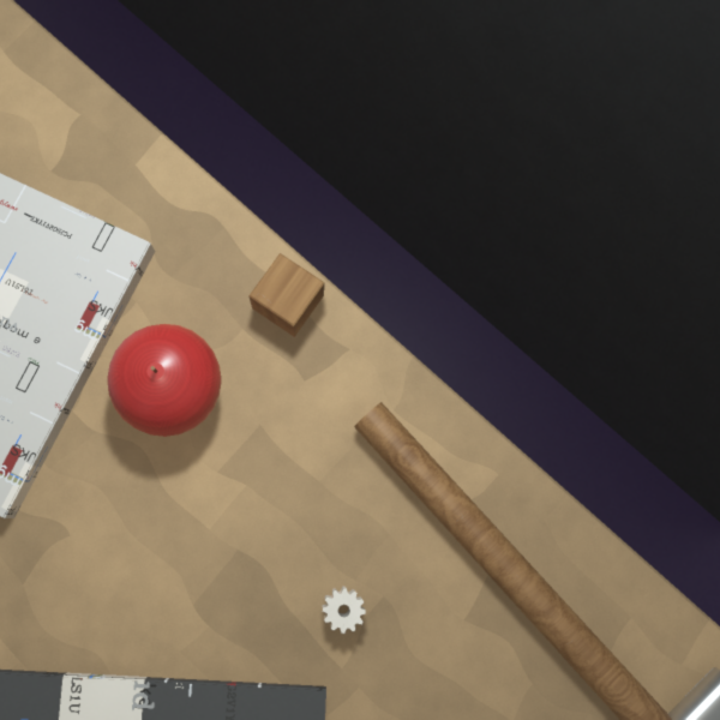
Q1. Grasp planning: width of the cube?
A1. Around 3.9 centimeters, I'd say.

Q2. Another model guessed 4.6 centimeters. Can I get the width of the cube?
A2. Approximately 3.9 centimeters.

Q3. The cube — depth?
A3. Approximately 56.6 centimeters.

